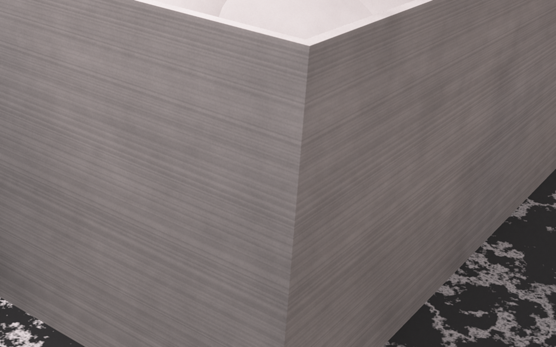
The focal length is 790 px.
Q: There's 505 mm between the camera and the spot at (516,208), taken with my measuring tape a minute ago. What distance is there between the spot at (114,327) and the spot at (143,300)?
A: It comes to 28 mm.
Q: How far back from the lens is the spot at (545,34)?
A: 438 mm.
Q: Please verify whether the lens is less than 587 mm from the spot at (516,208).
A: Yes.
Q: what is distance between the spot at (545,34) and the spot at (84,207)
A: Straight line: 270 mm.
